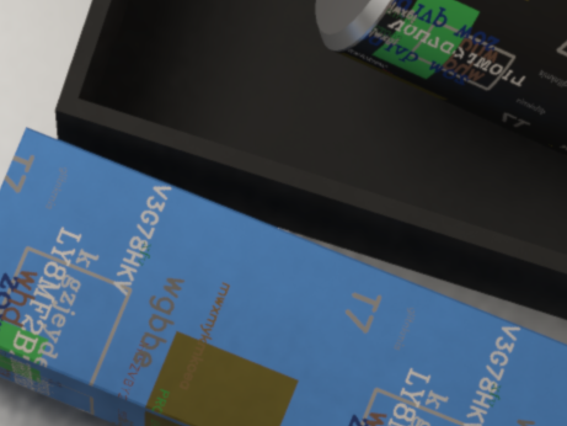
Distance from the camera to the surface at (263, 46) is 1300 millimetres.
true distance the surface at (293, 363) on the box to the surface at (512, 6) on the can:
135 millimetres.
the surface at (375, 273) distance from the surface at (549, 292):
68 millimetres.
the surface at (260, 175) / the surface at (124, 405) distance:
87 millimetres.
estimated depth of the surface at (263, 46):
1300 millimetres.
